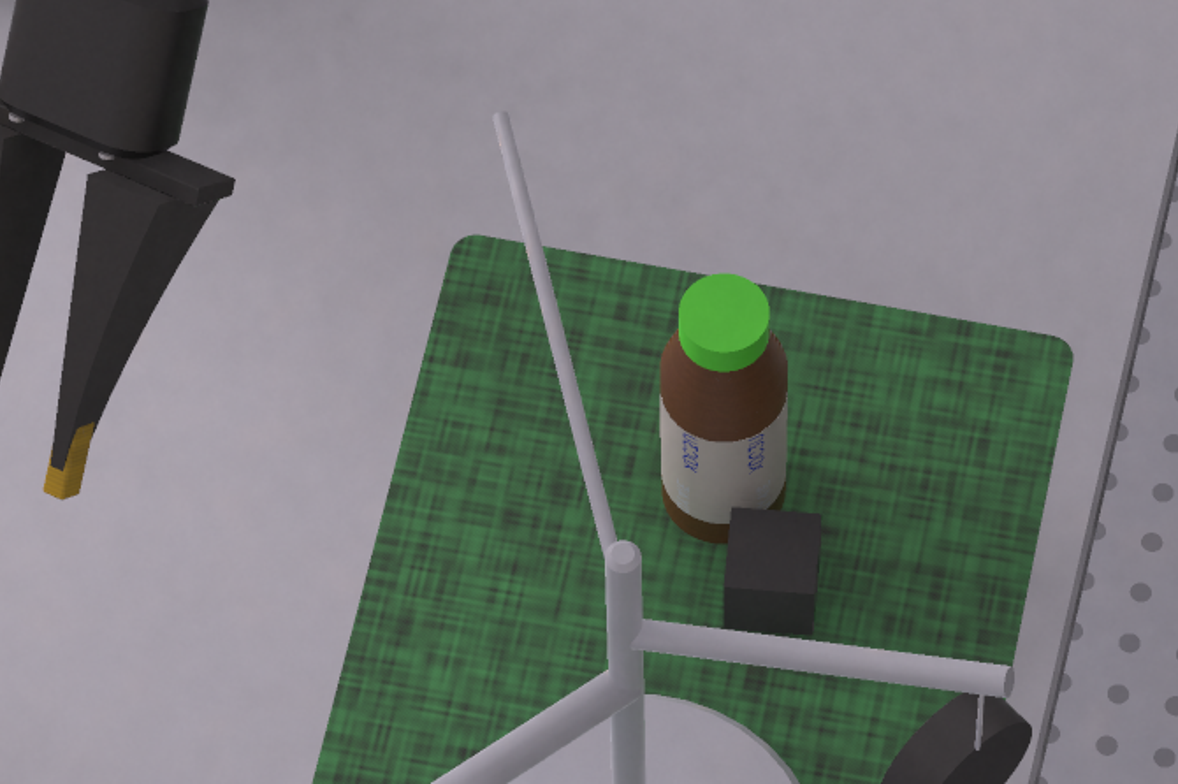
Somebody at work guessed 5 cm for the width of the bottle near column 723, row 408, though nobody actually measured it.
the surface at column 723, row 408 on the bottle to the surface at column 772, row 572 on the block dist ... 7 cm
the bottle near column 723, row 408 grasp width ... 4 cm
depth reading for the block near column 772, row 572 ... 212 cm
